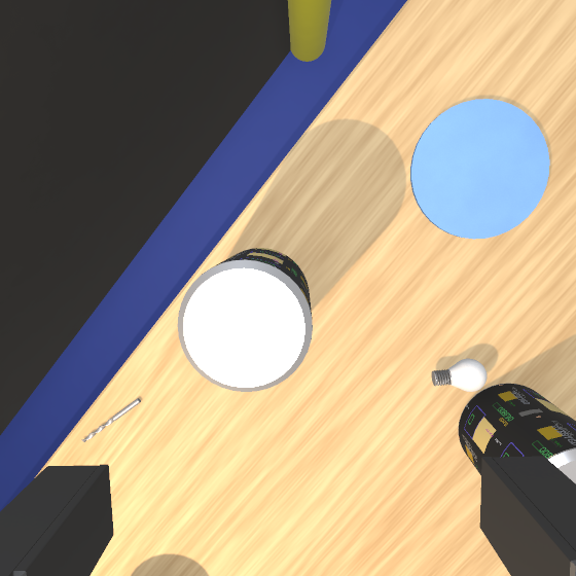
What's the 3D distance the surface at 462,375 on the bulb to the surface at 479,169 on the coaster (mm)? 151 millimeters
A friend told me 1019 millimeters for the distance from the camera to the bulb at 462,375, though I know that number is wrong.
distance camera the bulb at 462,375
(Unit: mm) 341 millimeters
